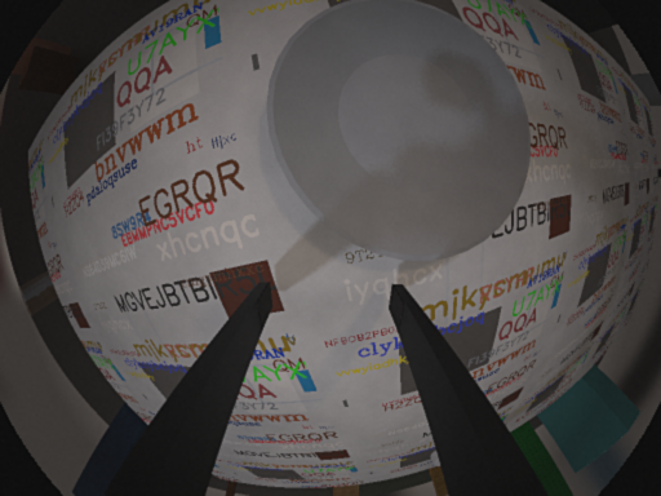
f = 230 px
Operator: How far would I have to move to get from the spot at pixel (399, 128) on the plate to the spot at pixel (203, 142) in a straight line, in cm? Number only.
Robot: 11.2
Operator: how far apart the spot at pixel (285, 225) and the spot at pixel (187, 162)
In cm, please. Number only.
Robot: 7.4
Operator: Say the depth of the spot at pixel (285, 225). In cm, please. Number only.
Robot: 12.5
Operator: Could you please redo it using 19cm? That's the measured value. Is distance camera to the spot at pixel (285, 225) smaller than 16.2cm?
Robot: Nope.
